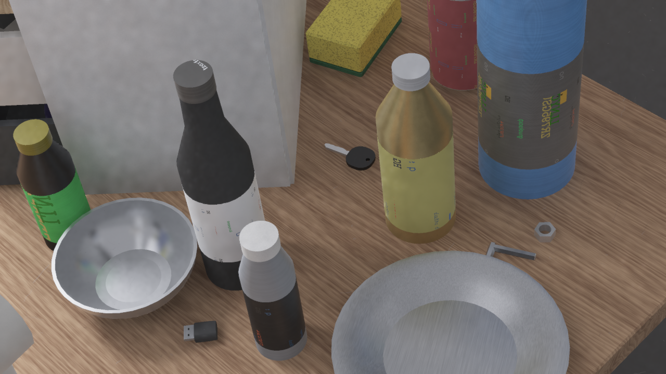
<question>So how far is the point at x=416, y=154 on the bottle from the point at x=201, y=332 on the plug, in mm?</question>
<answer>234</answer>
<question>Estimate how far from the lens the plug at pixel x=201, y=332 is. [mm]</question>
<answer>1058</answer>
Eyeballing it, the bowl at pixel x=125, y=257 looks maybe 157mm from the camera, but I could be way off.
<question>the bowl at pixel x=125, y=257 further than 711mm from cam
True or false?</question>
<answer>true</answer>
